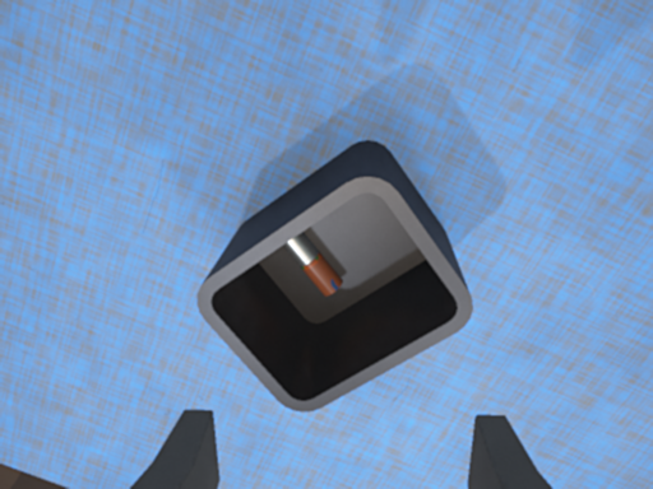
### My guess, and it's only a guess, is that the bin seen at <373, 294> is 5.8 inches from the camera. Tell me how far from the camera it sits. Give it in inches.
The camera depth at the bin seen at <373, 294> is 12.5 inches.

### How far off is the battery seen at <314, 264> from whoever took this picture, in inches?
Measured from the camera, the battery seen at <314, 264> is 11.9 inches away.

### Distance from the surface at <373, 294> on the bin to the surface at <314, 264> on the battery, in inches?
The vector from the surface at <314, 264> on the battery to the surface at <373, 294> on the bin has a length of 1.7 inches.

